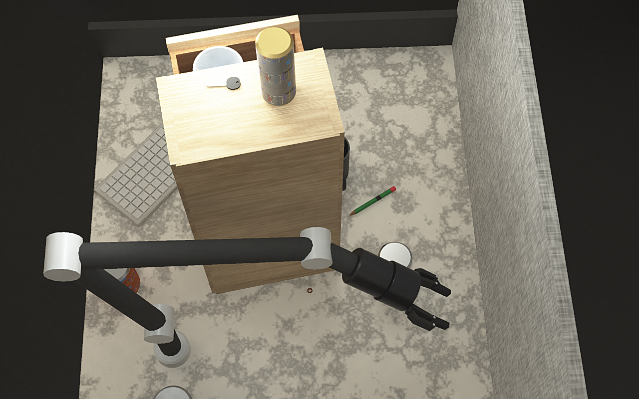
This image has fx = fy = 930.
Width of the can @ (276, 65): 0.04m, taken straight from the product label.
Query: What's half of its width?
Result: 0.02m
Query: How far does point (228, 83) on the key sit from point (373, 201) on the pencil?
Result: about 0.47m
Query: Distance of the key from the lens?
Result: about 1.1m
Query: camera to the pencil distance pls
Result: about 1.5m
